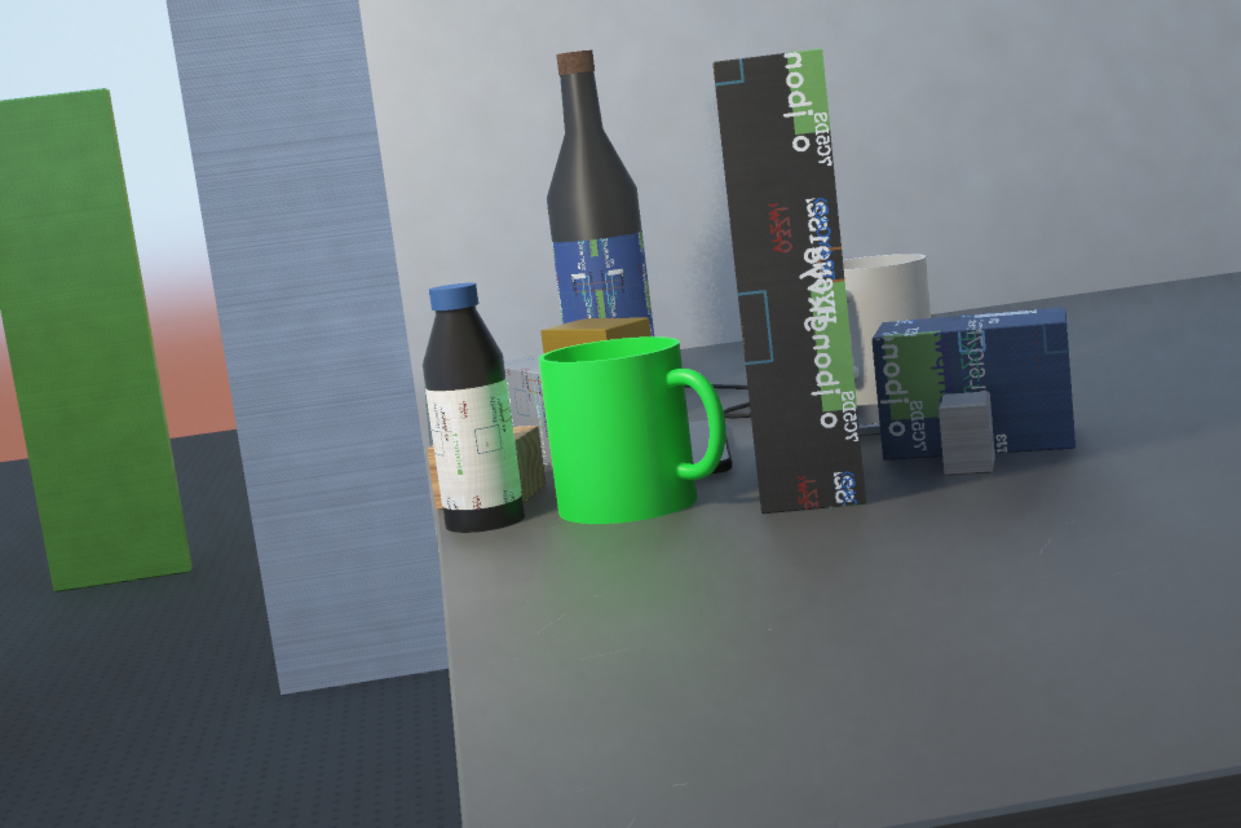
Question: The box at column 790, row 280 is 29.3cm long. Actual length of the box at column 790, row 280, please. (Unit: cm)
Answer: 29.3cm

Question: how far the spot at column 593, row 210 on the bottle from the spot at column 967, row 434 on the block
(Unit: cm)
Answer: approximately 46.6cm

